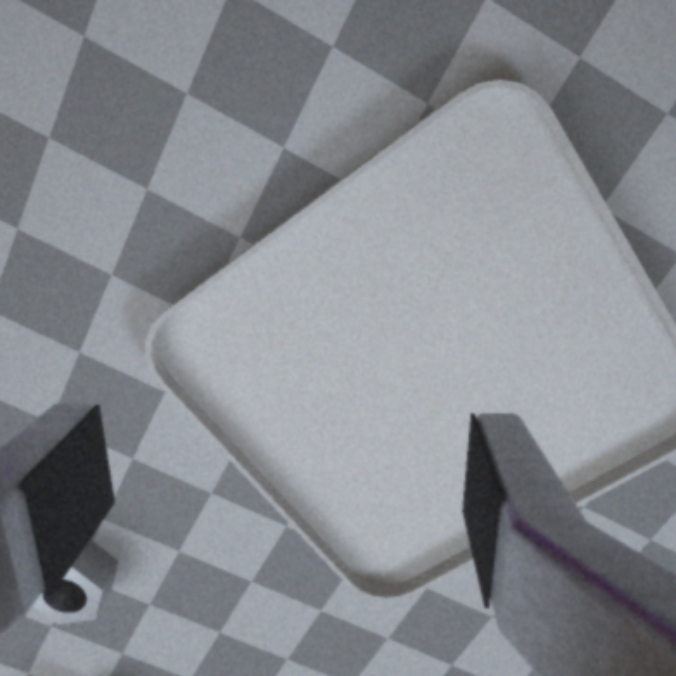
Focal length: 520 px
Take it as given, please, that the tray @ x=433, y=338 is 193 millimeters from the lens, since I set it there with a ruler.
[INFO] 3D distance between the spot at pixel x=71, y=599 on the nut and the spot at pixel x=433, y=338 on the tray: 195 millimeters.
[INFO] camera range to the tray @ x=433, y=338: 193 millimeters.
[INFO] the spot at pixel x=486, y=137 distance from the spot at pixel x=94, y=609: 246 millimeters.
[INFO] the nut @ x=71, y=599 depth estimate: 244 millimeters.
